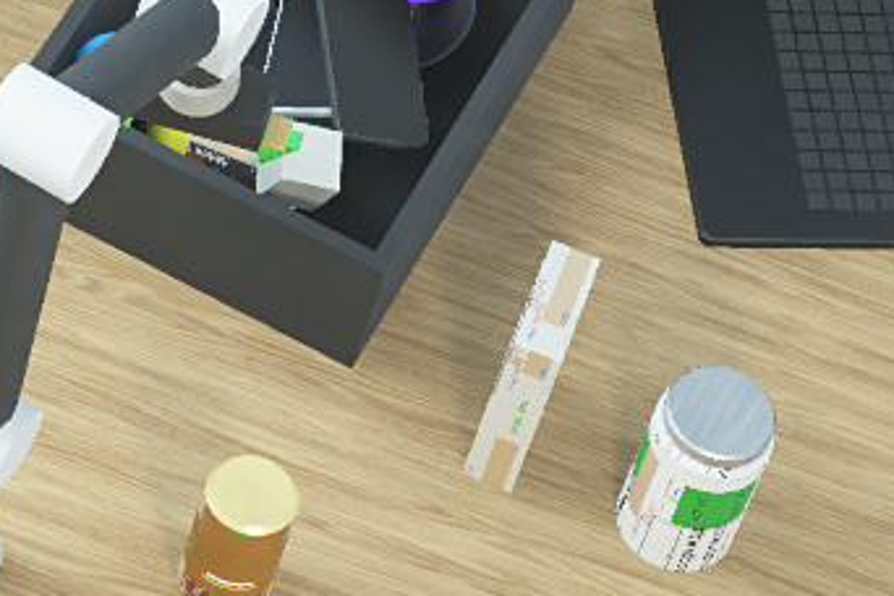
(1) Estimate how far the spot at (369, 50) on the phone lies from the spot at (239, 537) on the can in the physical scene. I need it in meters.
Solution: Roughly 0.45 m.
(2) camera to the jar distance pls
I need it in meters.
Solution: Roughly 4.23 m.
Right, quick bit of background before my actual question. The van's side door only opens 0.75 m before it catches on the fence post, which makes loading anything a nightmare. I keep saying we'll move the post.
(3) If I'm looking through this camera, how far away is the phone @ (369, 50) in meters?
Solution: Roughly 4.43 m.
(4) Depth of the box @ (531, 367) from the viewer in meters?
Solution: Roughly 4.23 m.
